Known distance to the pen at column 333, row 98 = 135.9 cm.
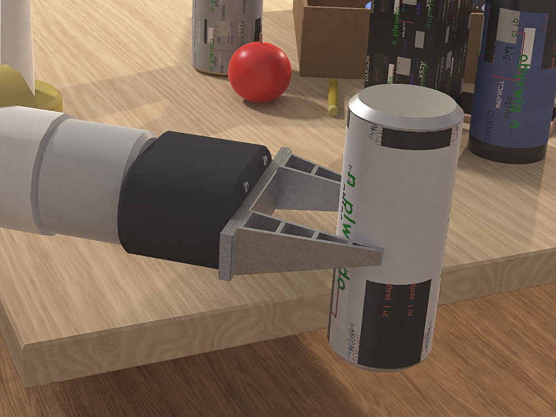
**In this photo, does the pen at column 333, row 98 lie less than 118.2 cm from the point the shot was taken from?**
No.

